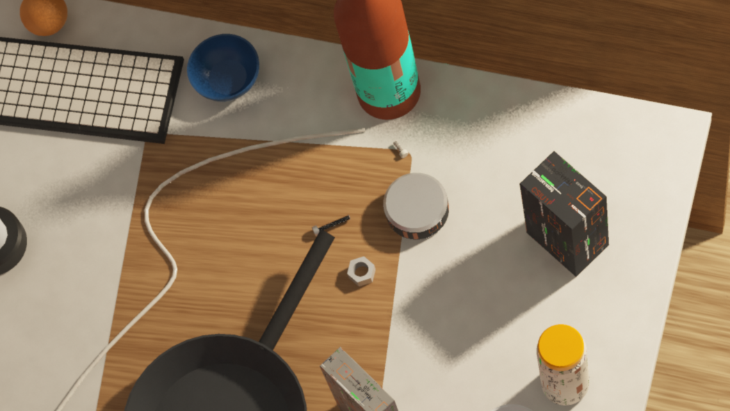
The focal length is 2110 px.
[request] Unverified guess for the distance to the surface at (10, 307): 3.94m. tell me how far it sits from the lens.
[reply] 2.83m
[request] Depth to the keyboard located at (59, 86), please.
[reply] 2.93m
